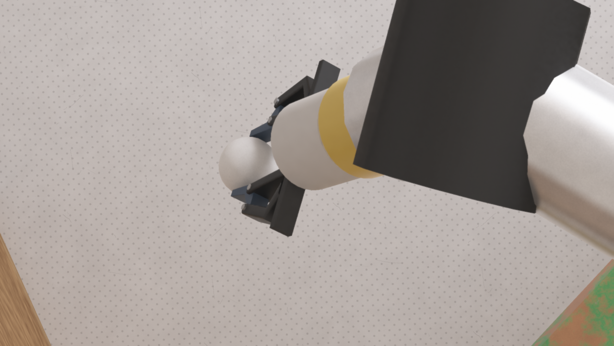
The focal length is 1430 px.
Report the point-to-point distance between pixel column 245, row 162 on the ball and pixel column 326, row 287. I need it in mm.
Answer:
951
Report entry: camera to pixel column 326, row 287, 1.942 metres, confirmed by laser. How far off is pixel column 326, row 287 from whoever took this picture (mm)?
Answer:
1942
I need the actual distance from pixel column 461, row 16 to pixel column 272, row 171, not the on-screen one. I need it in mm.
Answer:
286
